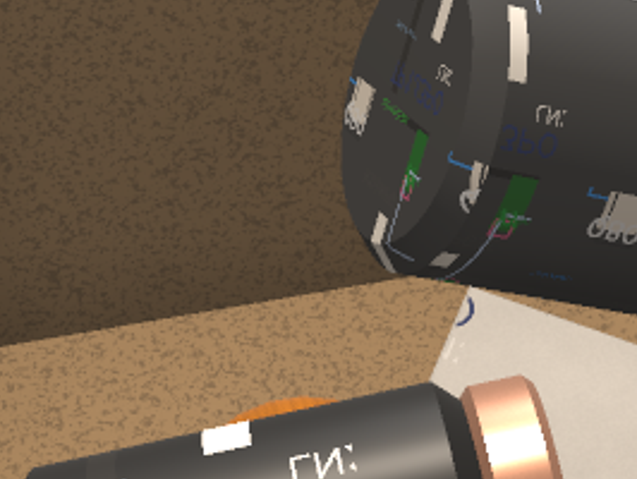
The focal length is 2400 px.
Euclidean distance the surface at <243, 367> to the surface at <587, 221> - 216 mm
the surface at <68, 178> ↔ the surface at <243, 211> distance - 54 mm
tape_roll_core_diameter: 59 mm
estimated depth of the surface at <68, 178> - 694 mm
